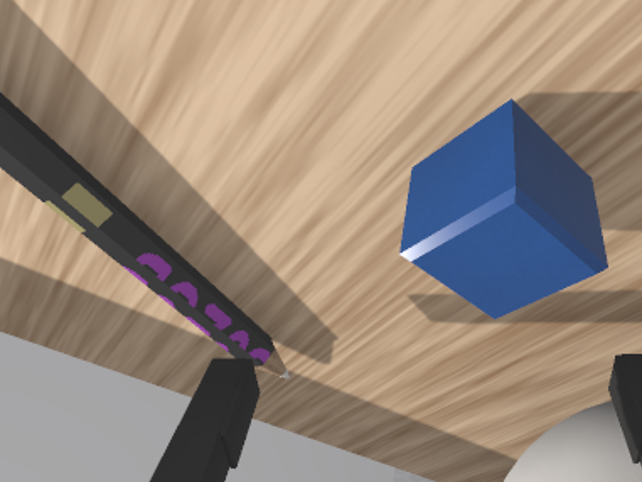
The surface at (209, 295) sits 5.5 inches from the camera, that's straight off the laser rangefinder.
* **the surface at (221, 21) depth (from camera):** 3.5 inches
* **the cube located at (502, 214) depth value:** 3 inches
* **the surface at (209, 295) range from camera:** 5.5 inches
